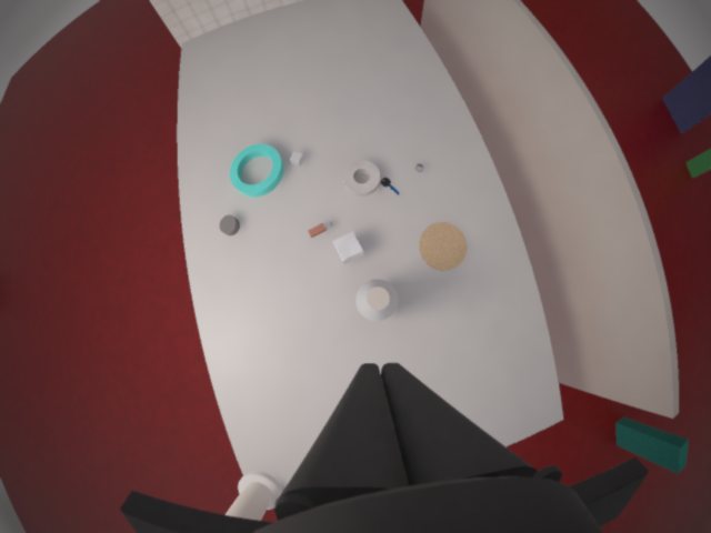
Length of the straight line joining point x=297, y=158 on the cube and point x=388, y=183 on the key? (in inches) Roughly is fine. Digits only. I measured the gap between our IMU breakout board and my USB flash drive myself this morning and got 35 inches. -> 7
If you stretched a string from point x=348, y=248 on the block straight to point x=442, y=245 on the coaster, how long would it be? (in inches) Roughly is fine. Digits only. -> 7
